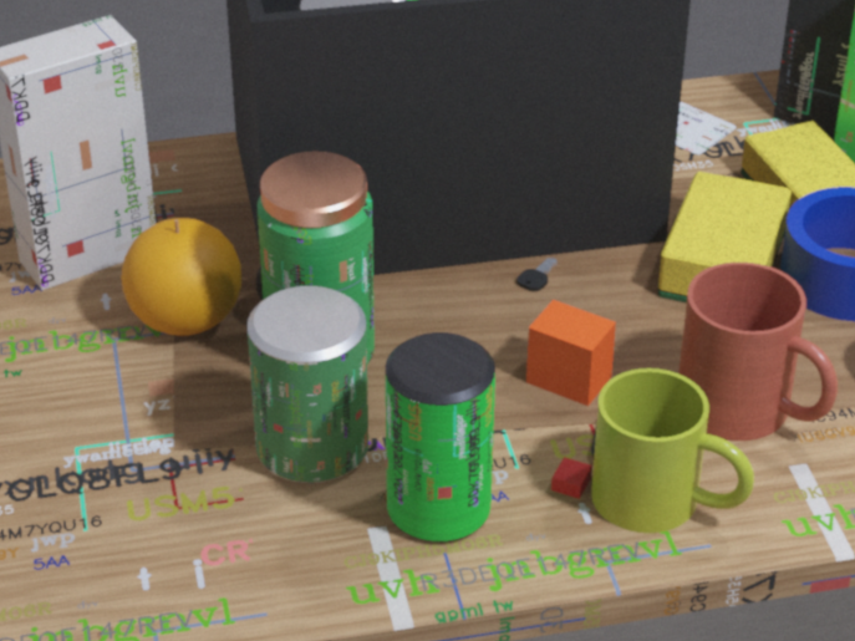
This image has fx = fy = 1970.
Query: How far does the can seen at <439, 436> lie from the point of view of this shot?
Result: Around 1.166 metres.
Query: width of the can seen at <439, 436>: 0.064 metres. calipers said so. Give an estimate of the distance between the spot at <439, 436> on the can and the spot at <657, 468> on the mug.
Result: I get 0.139 metres.
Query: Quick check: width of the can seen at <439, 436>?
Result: From what you told me, 0.064 metres.
